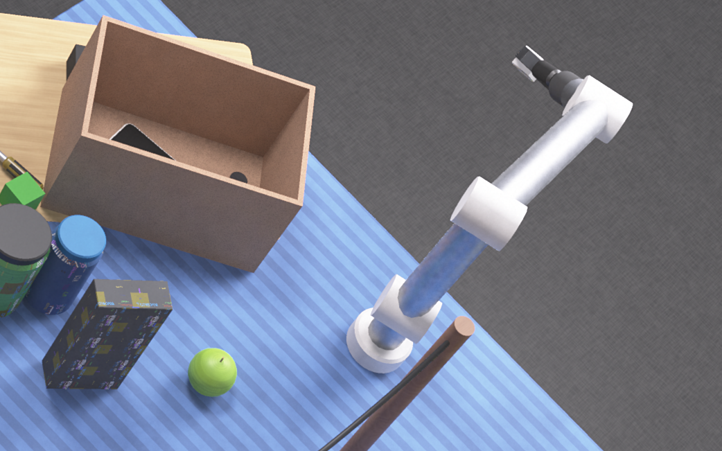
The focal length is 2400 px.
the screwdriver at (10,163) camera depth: 3.12 m
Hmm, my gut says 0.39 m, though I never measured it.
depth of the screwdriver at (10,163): 3.12 m
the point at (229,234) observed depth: 3.14 m
